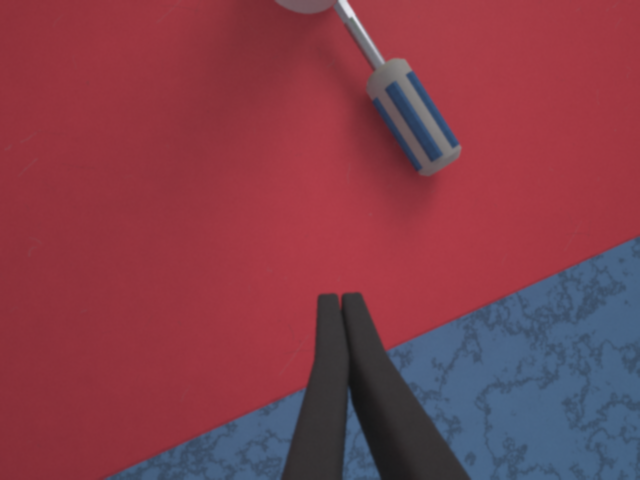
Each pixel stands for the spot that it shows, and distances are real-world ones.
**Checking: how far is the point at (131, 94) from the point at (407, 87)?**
12.1cm

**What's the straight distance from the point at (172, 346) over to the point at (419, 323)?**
11.2cm

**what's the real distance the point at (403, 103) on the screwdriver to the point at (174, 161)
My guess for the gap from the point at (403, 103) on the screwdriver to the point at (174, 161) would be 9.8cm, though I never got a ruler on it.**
10.4cm

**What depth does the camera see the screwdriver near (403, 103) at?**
16.8cm

